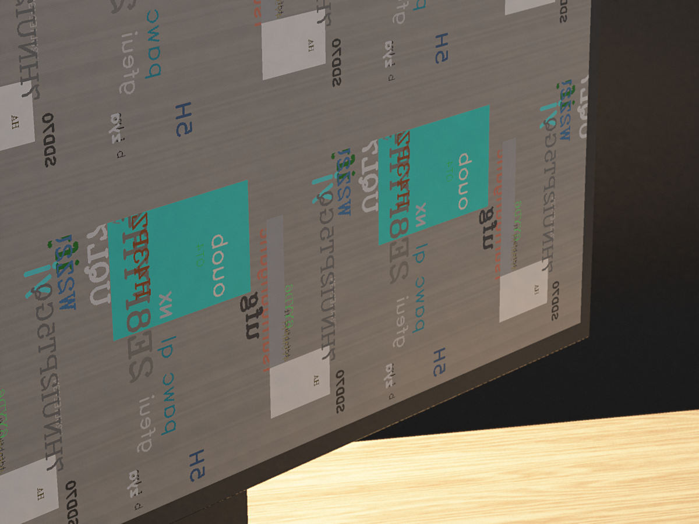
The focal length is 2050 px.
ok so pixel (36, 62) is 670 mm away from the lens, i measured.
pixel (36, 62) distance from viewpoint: 670 mm
